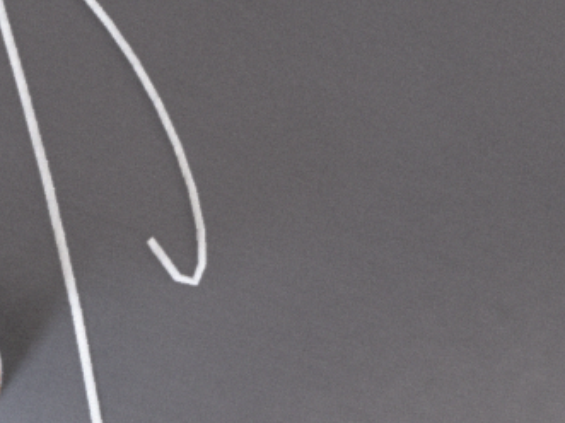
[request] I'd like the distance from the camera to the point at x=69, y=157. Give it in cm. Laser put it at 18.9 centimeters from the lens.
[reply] 18.9 centimeters
